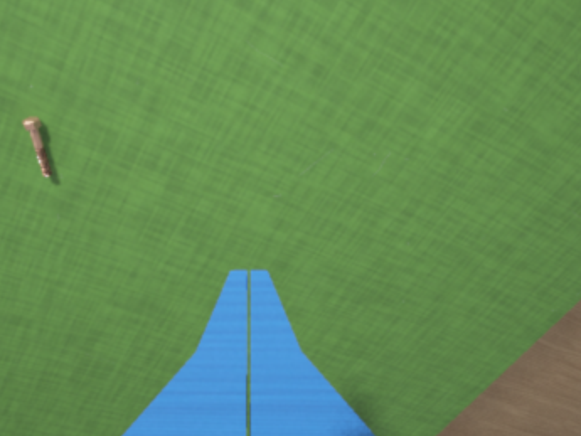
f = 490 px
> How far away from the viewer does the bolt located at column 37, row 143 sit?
0.204 m
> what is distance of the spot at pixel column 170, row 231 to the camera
0.247 m
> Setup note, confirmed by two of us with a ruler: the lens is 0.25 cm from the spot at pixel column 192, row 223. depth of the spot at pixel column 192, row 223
I think there's been a mix-up: it looks like 0.246 m, not 0.25 cm.
